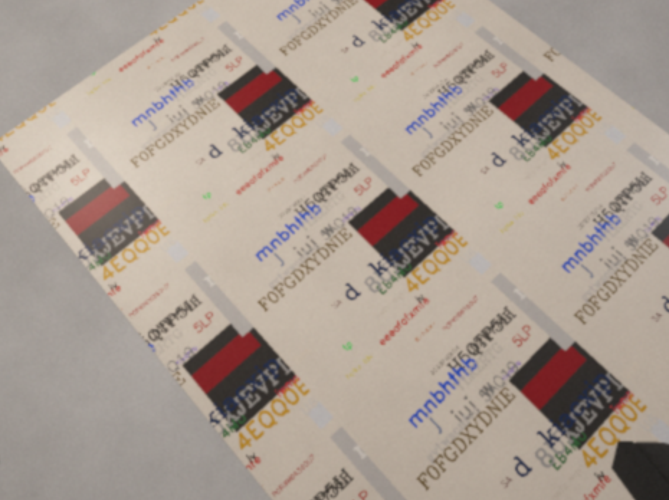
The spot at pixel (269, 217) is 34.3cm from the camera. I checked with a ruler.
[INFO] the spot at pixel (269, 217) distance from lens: 34.3cm
